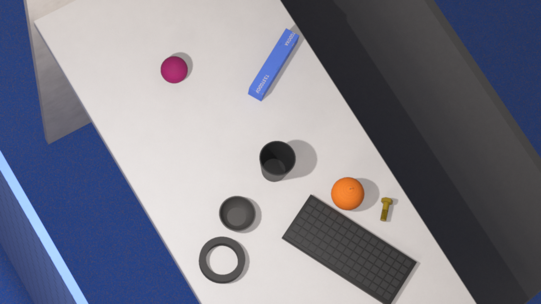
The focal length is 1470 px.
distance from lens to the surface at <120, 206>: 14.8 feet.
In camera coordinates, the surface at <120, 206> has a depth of 14.8 feet.
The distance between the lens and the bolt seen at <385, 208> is 11.7 feet.
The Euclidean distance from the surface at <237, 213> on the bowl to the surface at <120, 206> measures 3.4 feet.
